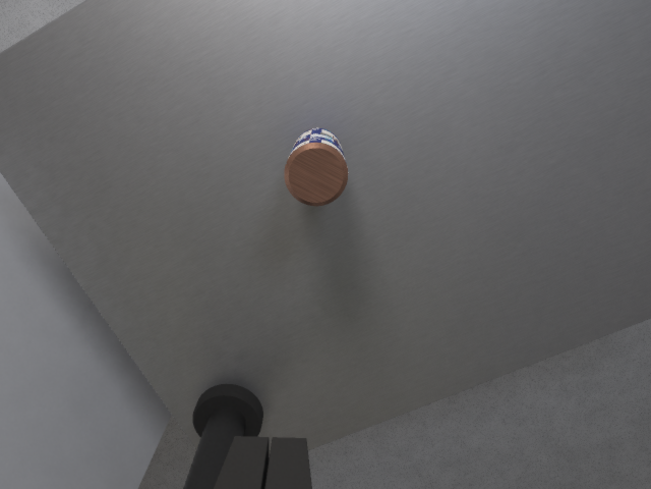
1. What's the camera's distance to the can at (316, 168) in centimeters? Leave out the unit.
38.5
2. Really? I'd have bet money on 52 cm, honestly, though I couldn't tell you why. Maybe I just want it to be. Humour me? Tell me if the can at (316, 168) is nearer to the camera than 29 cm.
no
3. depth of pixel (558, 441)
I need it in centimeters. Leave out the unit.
158.4
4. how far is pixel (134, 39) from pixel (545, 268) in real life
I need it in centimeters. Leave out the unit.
51.5
